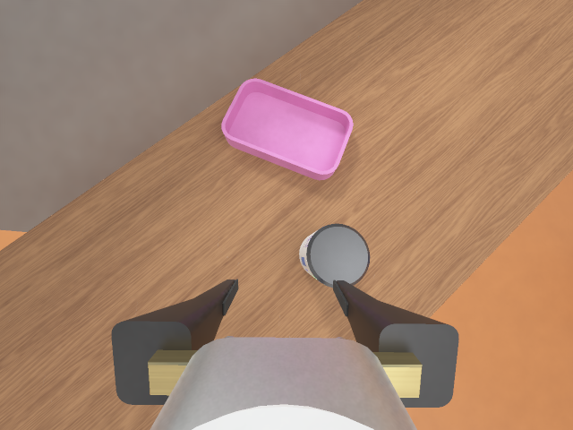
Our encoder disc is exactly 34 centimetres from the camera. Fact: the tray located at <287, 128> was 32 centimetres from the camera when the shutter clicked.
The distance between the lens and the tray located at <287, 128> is 32 centimetres.
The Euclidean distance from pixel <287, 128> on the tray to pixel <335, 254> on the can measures 21 centimetres.
